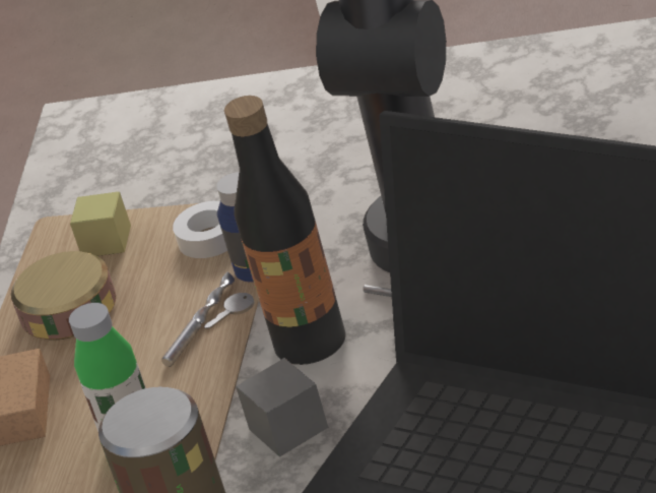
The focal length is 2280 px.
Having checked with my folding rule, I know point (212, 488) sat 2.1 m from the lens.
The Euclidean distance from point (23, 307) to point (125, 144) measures 0.36 m.
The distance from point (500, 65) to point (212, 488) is 0.79 m.
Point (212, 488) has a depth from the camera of 2.1 m.
